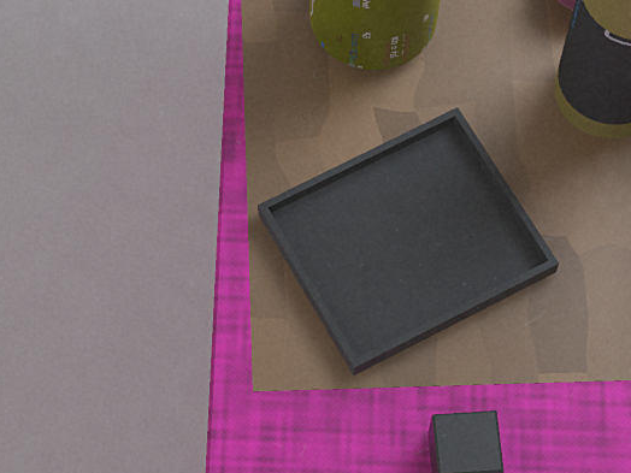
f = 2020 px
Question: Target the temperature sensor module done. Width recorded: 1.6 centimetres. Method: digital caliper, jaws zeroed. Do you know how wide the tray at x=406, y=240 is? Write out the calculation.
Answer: Distance from the camera ≈ 98.8 cm
Opposite edges: (303, 291), (508, 187)
Size in the image = √((508 − 303)² + (291 − 187)²) = 230 px
Real size = distance from the camera × size in the image / focal length = 98.8 × 230 / 2020 = 11.2 cm
